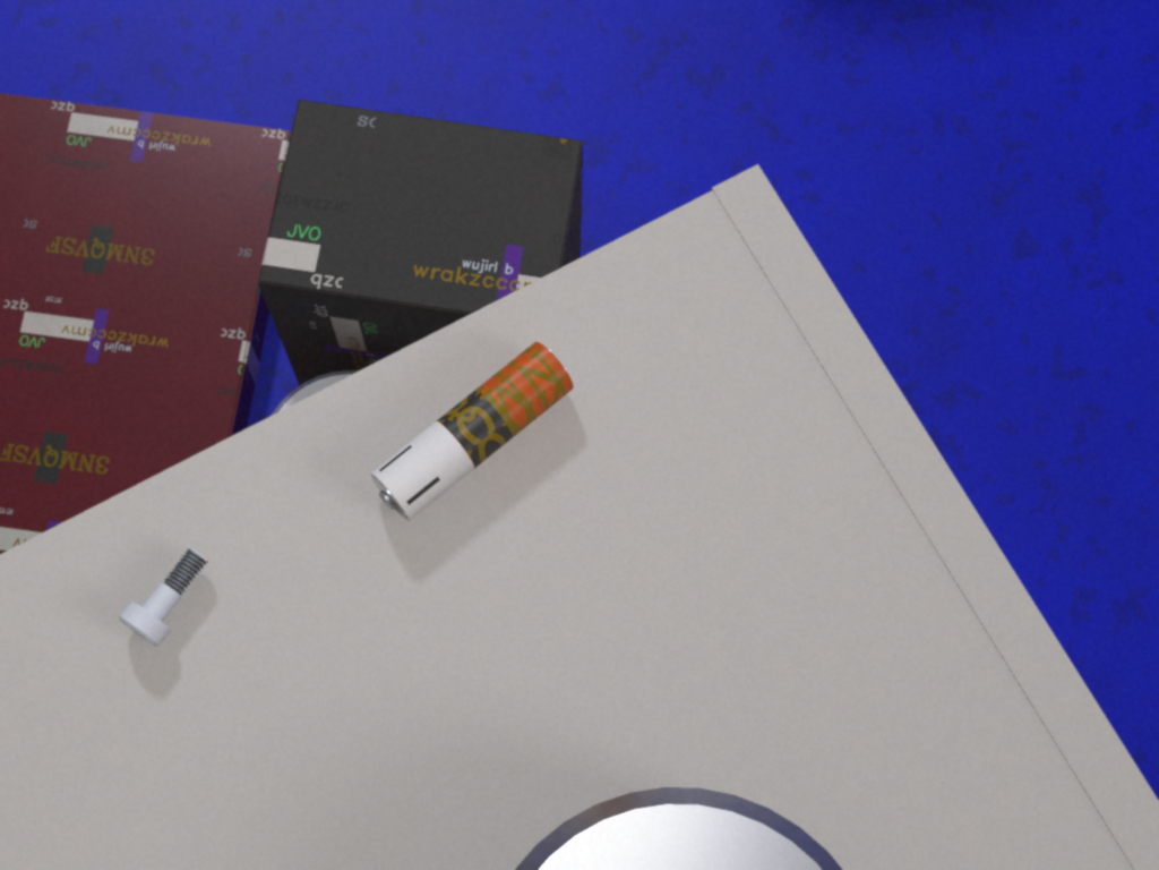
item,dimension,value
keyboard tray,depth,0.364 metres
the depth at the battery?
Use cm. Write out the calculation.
Actual size ≈ 5.2 cm
Edges: (384, 502), (559, 361)
Size in the image = √((559 - 384)² + (502 - 361)²) = 225 px
Focal length ≈ 1990 px
Distance from the camera = focal length · actual size / size in the image = 1990 · 5.2 / 225 = 46.0 cm
